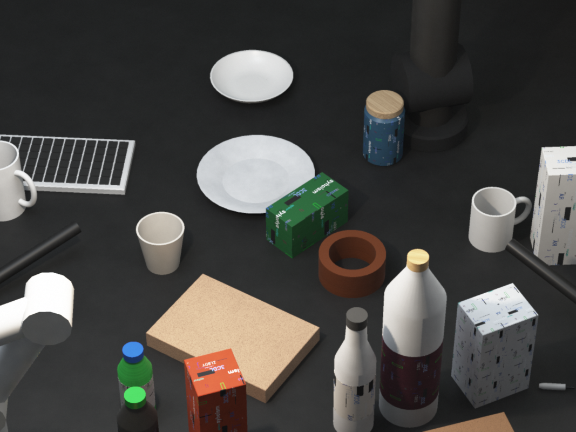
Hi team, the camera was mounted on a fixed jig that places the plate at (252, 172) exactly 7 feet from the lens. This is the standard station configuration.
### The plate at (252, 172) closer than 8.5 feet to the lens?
yes

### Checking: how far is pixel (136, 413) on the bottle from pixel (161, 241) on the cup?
1.1 feet

